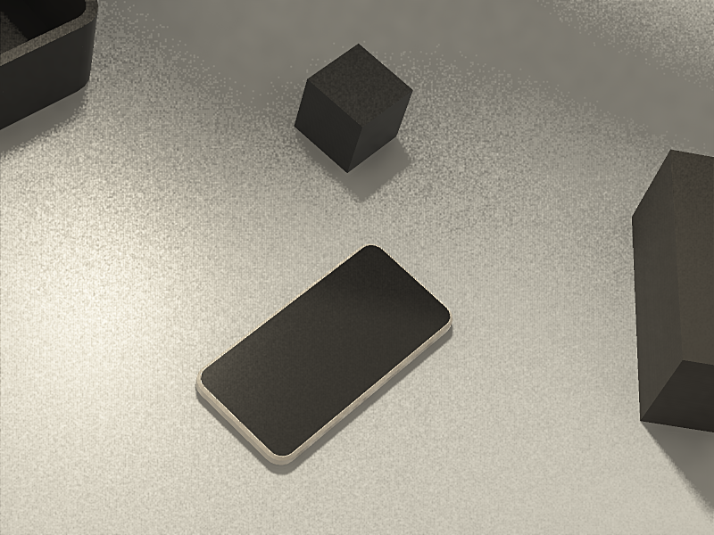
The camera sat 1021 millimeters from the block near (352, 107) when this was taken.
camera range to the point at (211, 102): 1060 millimeters
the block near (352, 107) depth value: 1021 millimeters
